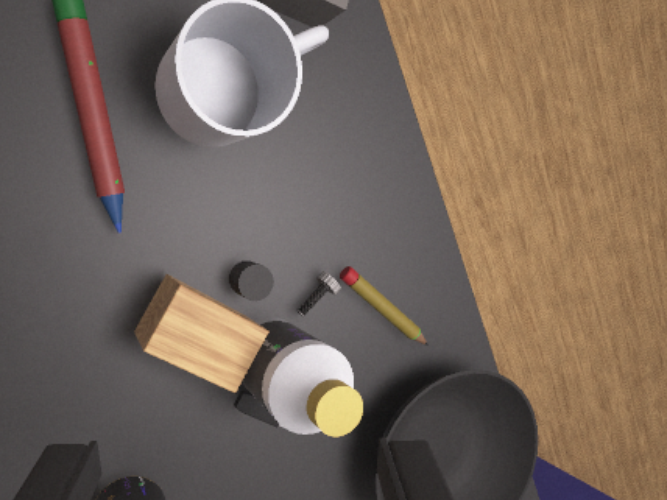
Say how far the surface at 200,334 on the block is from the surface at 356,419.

around 11 cm

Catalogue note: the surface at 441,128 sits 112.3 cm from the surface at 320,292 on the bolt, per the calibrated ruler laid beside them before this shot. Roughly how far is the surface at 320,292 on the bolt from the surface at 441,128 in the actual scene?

112.3 cm

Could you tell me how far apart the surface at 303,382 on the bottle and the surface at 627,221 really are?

around 172.6 cm

